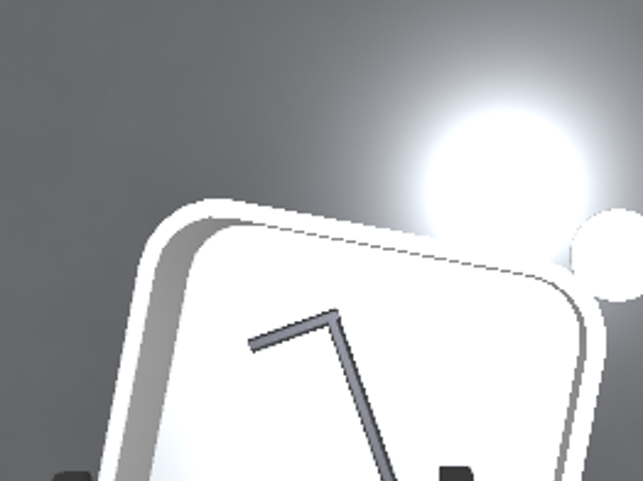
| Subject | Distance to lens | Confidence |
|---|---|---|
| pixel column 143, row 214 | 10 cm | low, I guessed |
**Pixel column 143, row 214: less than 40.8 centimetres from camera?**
yes

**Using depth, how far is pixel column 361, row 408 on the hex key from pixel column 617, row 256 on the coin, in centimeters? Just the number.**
8.2

